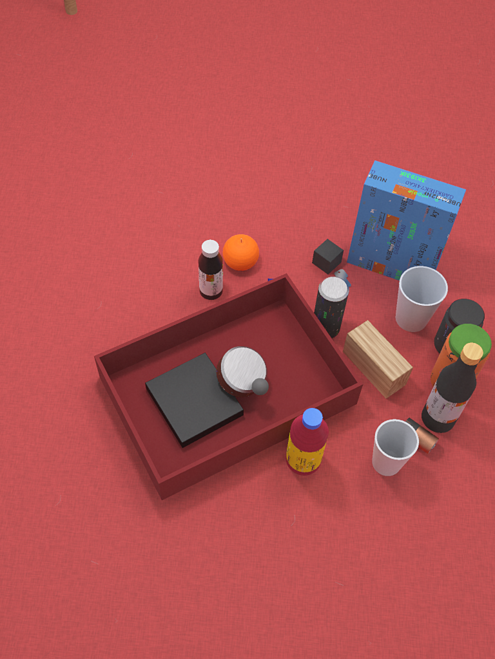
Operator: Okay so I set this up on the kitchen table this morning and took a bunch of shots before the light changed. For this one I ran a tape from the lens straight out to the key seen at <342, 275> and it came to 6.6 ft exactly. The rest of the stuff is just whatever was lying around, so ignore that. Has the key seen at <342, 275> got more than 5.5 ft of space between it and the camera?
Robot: yes
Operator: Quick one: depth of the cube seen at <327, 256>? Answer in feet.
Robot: 6.5 ft
